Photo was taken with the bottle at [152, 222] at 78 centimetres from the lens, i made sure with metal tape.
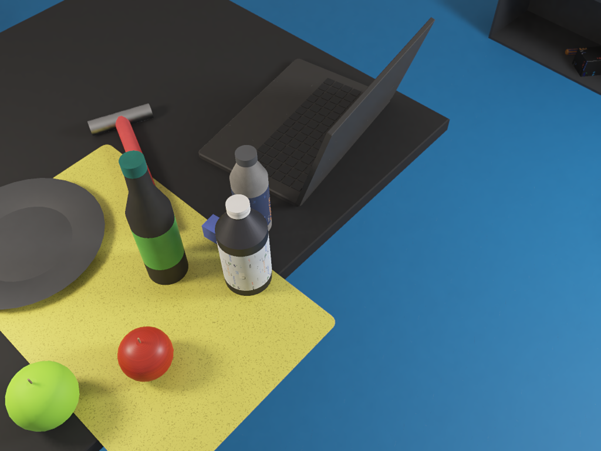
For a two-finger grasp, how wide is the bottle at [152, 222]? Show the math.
Depth = 78.0 cm (your figure)
Endpoints: (129, 225), (172, 209)
Apparent size = √((172 - 129)² + (225 - 209)²) = 46 px
Focal length ≈ 600 px
Physical size = depth · apparent size / focal length = 78.0 · 46 / 600 = 6.0 cm
